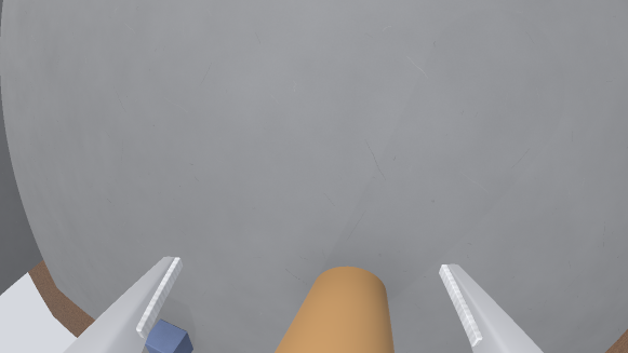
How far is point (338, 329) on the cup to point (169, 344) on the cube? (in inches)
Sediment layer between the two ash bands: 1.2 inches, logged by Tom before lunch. 9.9
